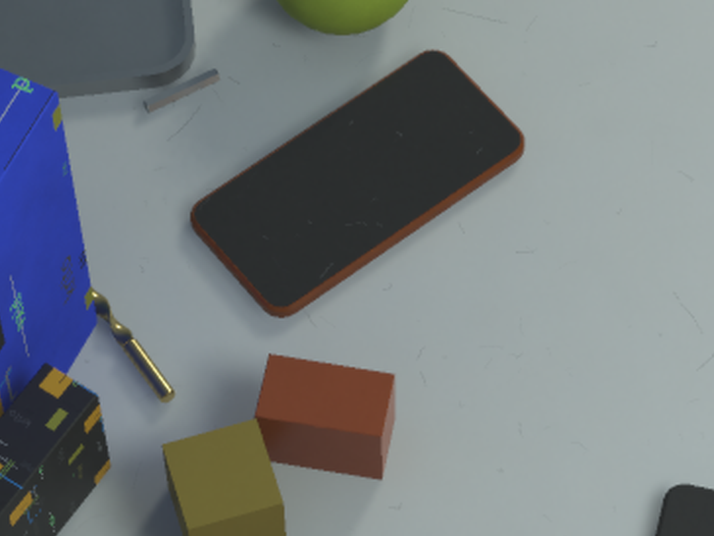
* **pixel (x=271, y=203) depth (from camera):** 1.48 m
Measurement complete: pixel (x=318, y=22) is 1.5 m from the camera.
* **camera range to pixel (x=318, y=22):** 1.5 m
